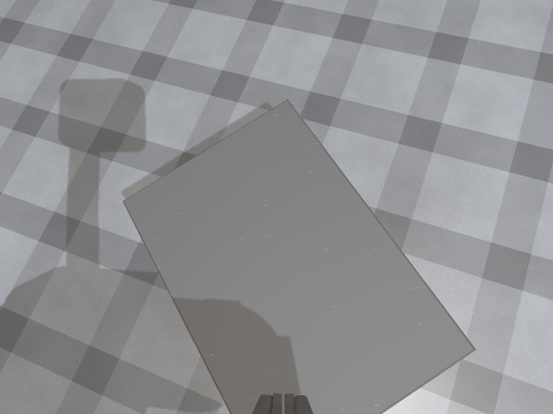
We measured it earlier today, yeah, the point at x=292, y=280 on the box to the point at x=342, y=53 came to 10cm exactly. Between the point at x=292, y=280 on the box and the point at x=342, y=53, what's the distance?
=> I'll go with the given 10cm.
